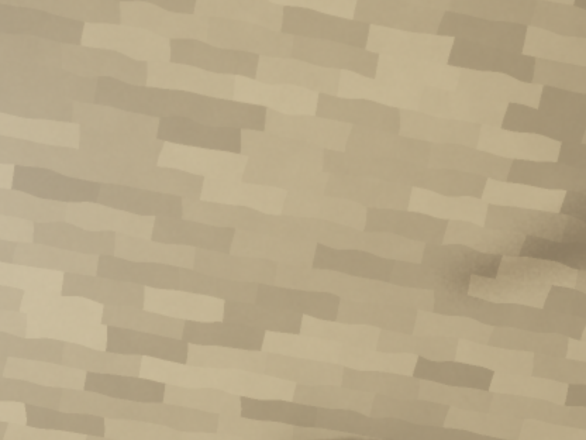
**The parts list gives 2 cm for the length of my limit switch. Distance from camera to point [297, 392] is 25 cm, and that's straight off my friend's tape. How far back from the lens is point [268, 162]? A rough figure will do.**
23 cm.

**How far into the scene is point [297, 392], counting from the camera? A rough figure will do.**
25 cm.

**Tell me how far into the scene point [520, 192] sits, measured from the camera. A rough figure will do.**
24 cm.

